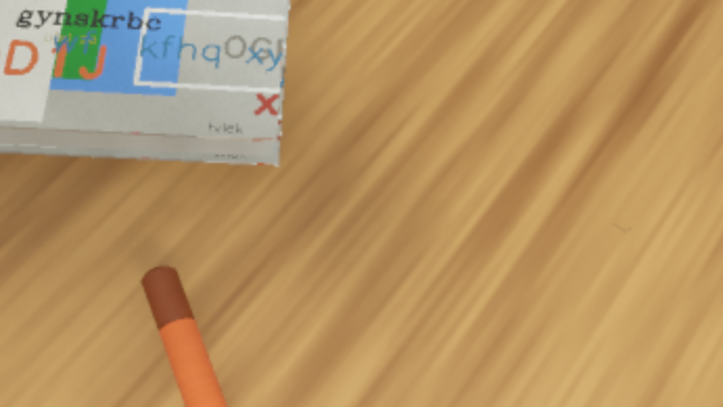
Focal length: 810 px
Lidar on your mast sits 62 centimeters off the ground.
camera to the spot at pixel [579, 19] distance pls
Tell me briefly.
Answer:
The spot at pixel [579, 19] has a depth from the camera of 24.1 centimeters.
